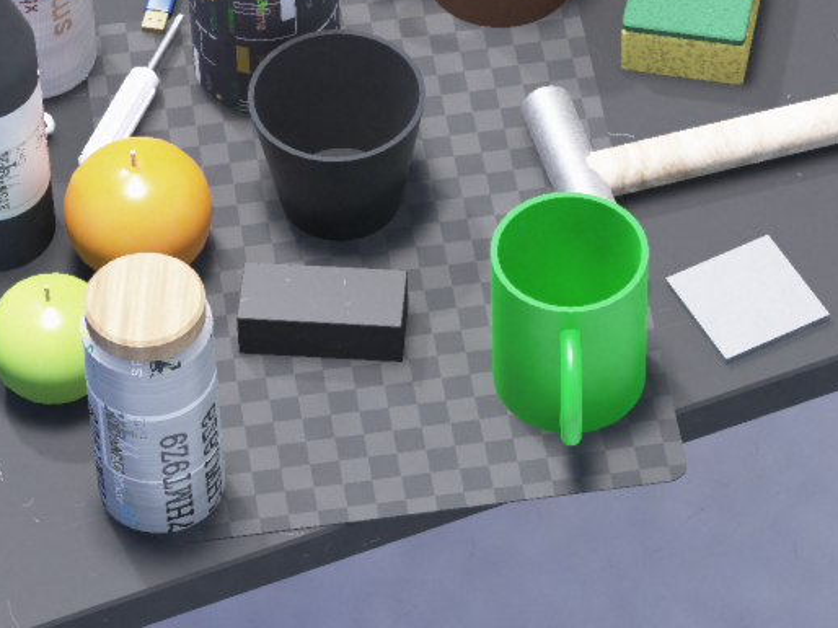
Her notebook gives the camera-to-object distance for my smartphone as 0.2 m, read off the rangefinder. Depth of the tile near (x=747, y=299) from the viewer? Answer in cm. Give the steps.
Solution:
Physical span ≈ 6.0 cm
Edges: (694, 322), (799, 276)
Apparent span = sqrt((799 - 694)^2 + (322 - 276)^2) = 115 px
Focal length ≈ 4870 px
Depth = focal length * physical span / apparent span = 4870 * 6.0 / 115 = 254.1 cm
